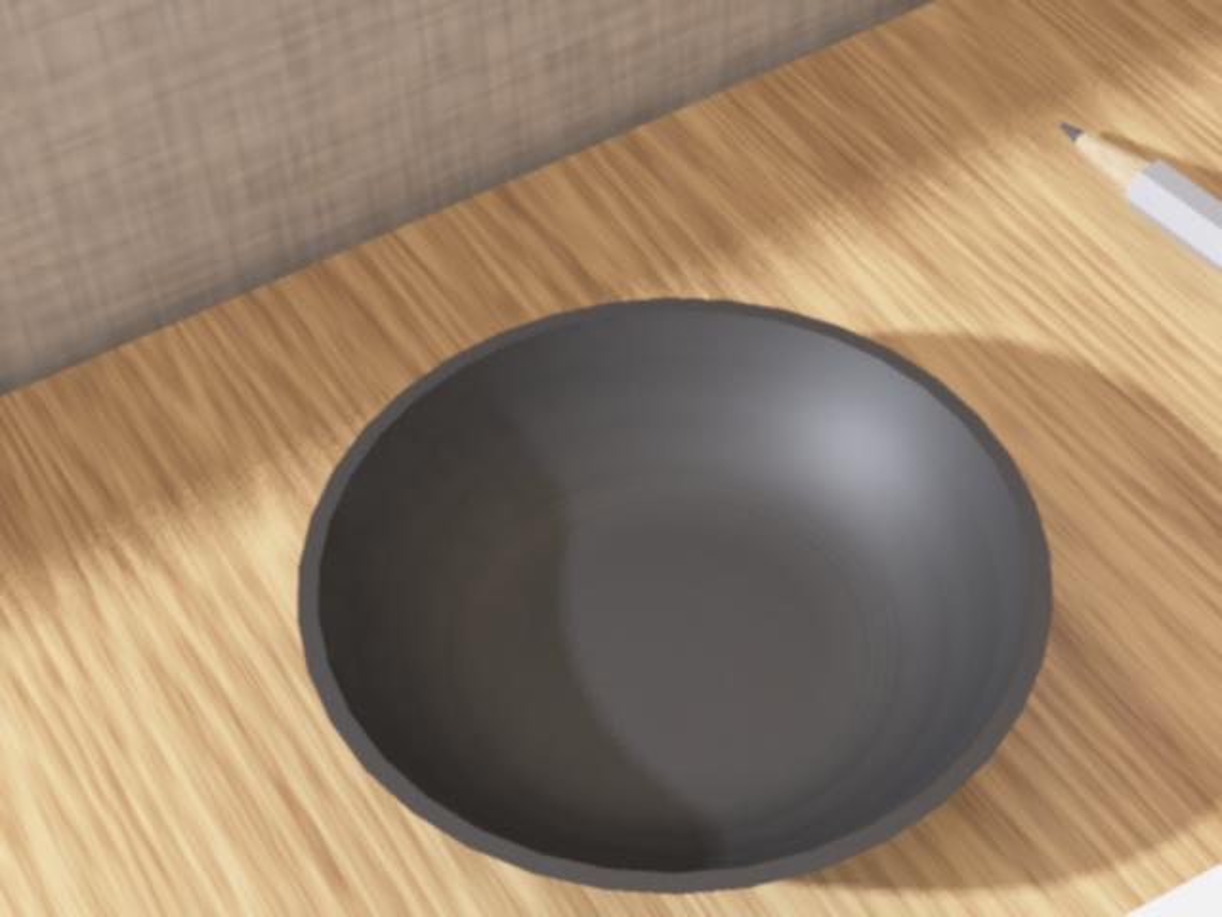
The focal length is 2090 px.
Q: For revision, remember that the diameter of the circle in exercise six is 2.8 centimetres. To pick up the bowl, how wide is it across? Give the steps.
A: Distance ≈ 29.3 cm
Edge pixels: (298, 597), (1053, 597)
Apparent size = 1053 - 298 = 755 px
Actual size = distance * apparent size / focal length = 29.3 * 755 / 2090 = 10.6 cm
